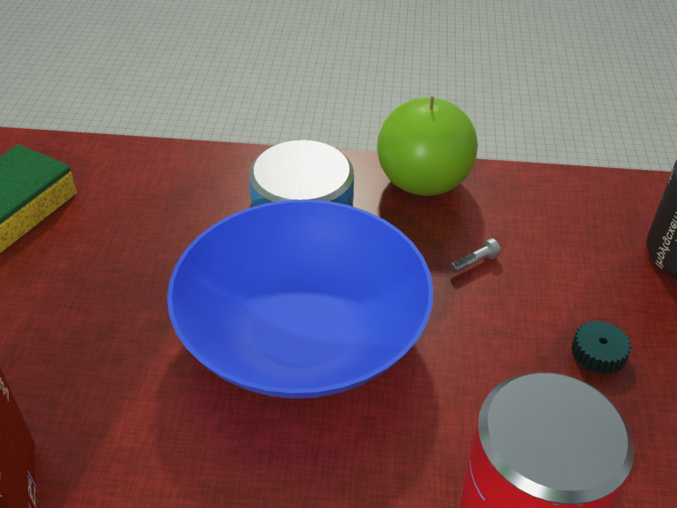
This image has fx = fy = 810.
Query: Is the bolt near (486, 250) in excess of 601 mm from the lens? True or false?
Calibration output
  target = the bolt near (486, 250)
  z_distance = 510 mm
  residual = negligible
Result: False.
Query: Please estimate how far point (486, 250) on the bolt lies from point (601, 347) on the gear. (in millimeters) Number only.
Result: 96
